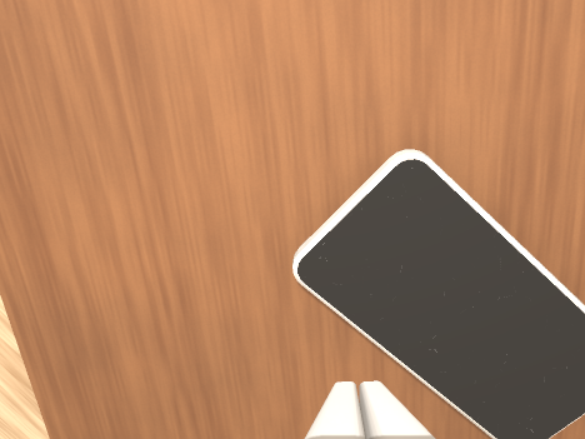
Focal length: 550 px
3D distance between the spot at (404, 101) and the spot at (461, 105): 2.1 centimeters
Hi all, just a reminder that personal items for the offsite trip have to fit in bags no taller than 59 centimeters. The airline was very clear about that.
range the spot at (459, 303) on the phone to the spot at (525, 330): 3.2 centimeters
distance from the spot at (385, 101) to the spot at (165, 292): 12.2 centimeters
